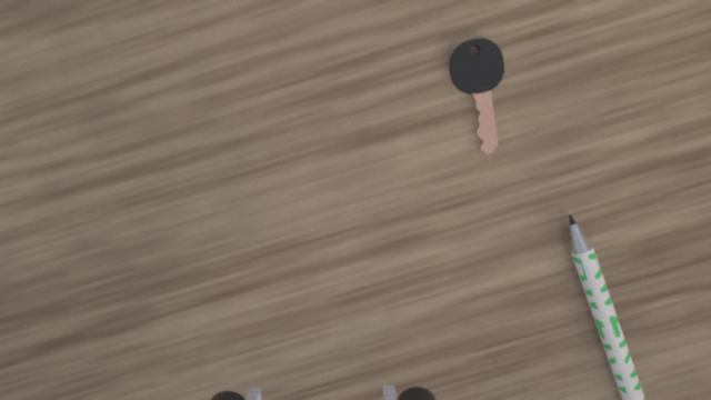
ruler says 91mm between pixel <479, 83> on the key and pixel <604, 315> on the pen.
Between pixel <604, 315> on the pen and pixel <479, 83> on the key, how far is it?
91mm.
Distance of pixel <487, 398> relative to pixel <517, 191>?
77mm.
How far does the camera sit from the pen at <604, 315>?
178mm.
